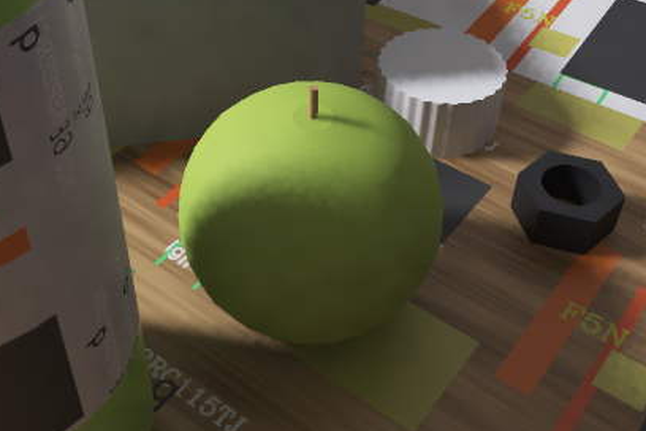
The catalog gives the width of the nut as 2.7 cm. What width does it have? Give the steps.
Actual size = 2.7 cm, as given
There's nothing to calculate: the width is 2.7 cm.
